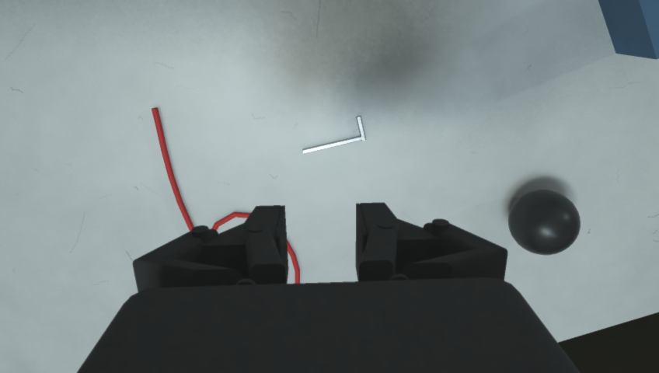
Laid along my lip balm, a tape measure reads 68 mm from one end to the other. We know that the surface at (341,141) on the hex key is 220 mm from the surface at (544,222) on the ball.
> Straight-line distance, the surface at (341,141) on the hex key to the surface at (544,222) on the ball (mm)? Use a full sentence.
Between the surface at (341,141) on the hex key and the surface at (544,222) on the ball, the distance is 220 mm.
